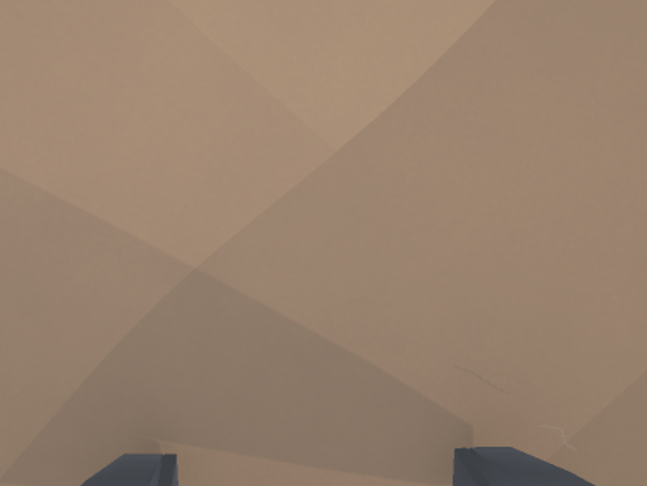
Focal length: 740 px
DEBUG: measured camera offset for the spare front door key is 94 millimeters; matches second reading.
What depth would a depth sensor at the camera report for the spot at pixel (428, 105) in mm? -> 104 millimeters
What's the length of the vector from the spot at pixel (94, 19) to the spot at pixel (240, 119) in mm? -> 24 millimeters
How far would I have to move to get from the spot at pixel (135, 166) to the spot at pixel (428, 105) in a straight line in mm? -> 41 millimeters
